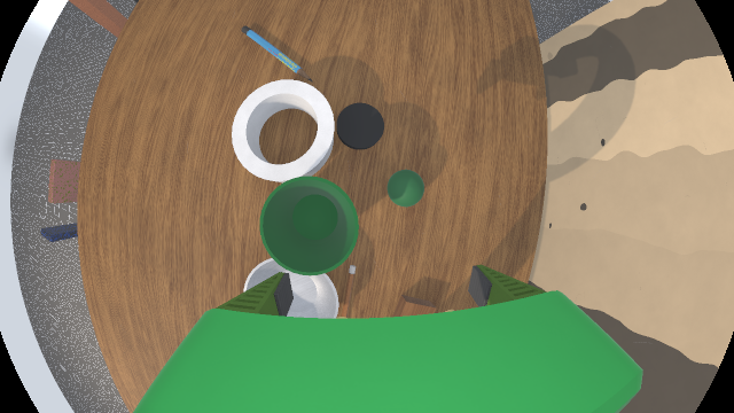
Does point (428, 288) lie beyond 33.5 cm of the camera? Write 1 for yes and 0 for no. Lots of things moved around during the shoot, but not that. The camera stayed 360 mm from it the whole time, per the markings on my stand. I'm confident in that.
1
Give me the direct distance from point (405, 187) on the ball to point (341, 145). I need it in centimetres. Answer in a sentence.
As the crow flies, point (405, 187) on the ball to point (341, 145) is 11 cm.
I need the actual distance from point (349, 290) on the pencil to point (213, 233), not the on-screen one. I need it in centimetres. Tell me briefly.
Straight-line distance, point (349, 290) on the pencil to point (213, 233): 22 cm.
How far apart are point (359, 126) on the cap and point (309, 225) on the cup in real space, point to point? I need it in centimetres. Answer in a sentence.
The straight-line distance between point (359, 126) on the cap and point (309, 225) on the cup is 15.2 cm.
